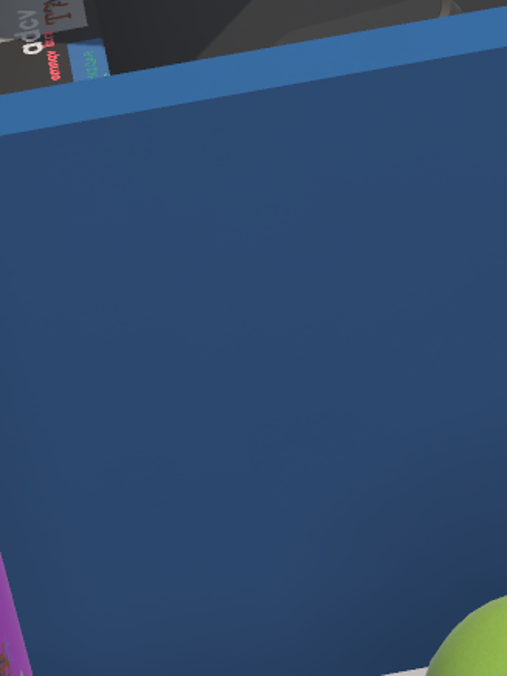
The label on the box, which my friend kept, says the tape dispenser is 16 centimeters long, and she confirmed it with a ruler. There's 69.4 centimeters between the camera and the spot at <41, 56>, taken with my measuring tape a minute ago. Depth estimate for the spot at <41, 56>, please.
69.4 centimeters.

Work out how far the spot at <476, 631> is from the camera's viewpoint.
50.8 centimeters.

